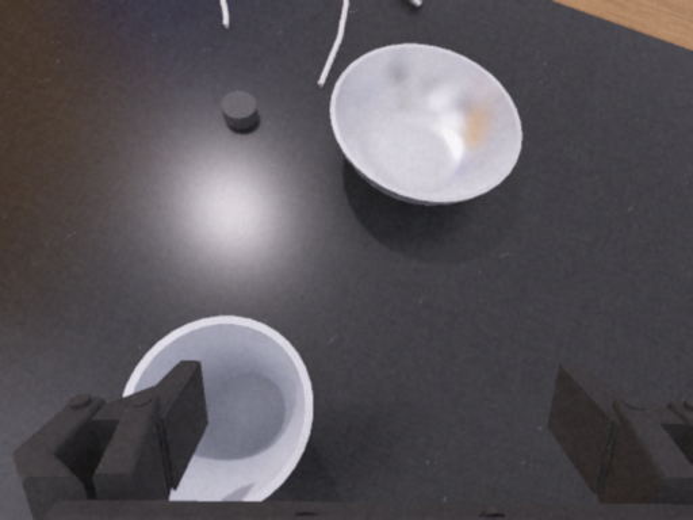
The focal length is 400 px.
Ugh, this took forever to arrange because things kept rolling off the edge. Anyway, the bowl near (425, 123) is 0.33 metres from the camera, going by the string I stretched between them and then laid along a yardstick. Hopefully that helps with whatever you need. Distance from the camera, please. 0.33 metres.
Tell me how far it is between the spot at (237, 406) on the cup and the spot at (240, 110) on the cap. 0.21 metres.
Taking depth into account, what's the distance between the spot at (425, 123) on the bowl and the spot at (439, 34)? 0.11 metres.
